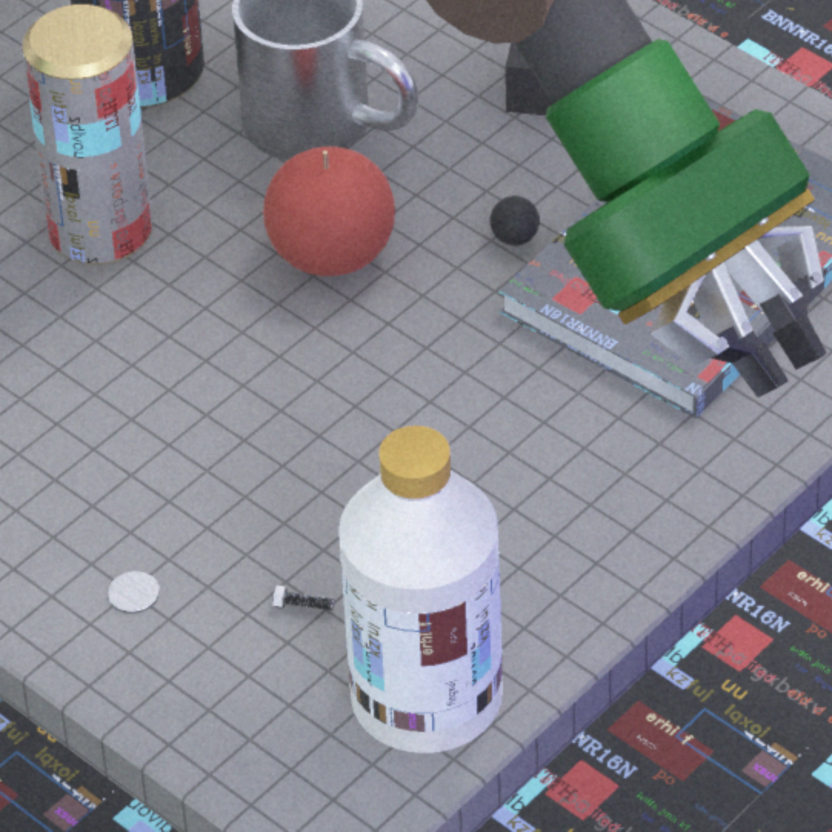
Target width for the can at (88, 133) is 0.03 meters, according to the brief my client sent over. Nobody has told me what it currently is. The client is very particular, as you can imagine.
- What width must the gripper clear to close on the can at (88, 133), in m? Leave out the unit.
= 0.05
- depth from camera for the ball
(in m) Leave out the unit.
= 1.95
